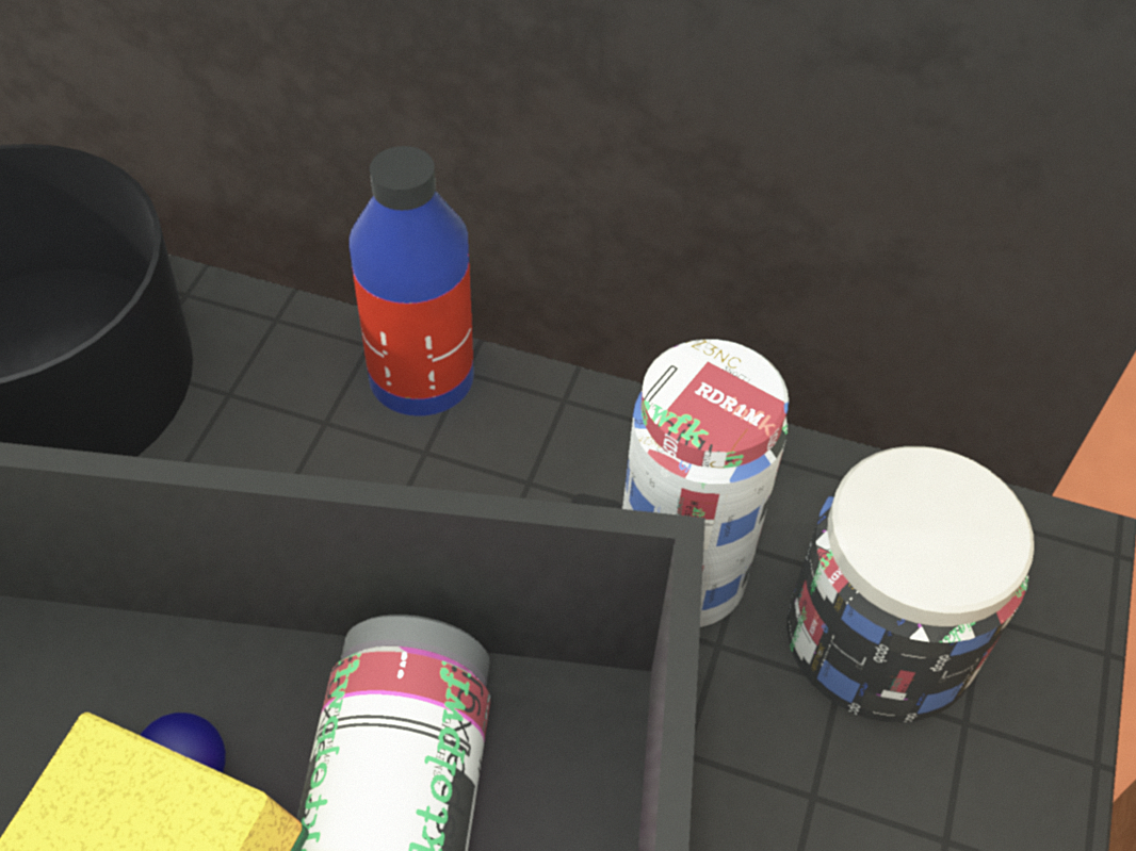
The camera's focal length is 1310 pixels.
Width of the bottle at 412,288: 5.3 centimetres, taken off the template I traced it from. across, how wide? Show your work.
Actual size = 5.3 cm (as stated)
Answer: 5.3 cm
